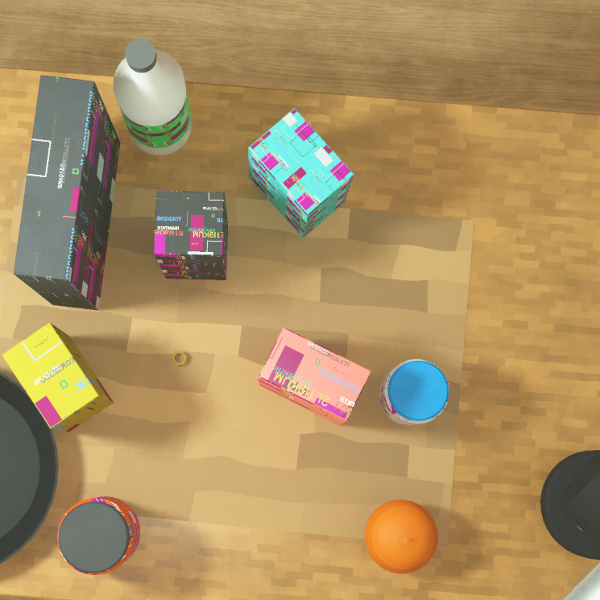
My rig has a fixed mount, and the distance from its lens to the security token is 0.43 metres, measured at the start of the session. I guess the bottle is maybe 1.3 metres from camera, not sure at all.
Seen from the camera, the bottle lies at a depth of 1.54 metres.
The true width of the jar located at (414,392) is 0.08 metres.
